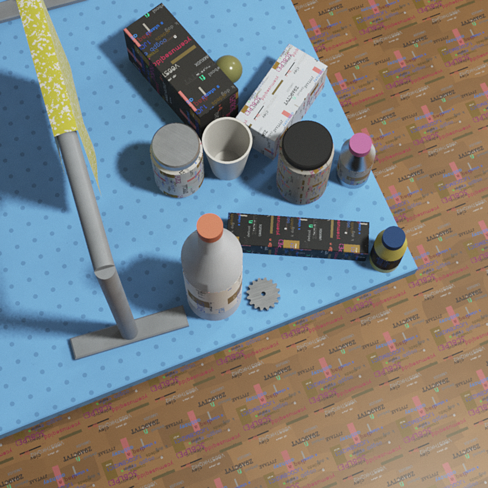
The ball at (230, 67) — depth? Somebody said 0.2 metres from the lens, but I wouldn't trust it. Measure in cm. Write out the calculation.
Real size ~ 4.0 cm
Endpoints: (222, 56), (241, 77)
Size in pixels = sqrt((241 - 222)**2 + (77 - 56)**2) = 28 px
Focal length ~ 1130 px
Distance from the camera = focal length * real size / size in pixels = 1130 * 4.0 / 28 = 161.4 cm
